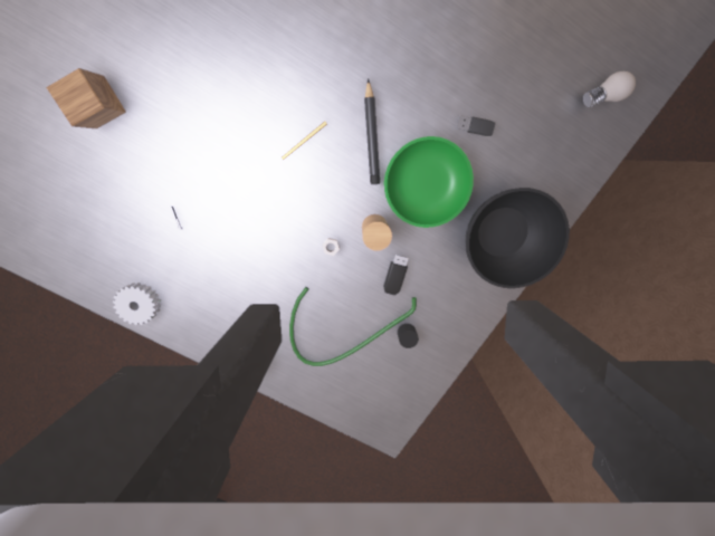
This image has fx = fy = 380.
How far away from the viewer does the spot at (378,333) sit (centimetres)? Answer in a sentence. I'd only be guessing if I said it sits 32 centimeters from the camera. The z-distance from the camera to the spot at (378,333) is 42.9 centimeters.
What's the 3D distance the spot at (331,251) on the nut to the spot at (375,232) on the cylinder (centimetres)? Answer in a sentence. A string stretched from the spot at (331,251) on the nut to the spot at (375,232) on the cylinder would measure 6.8 centimeters.
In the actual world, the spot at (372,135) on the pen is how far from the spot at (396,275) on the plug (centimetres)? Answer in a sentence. The Euclidean distance from the spot at (372,135) on the pen to the spot at (396,275) on the plug measures 14.4 centimeters.
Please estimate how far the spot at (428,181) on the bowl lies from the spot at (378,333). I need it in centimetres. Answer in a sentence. From the spot at (428,181) on the bowl to the spot at (378,333) it is 17.6 centimeters.
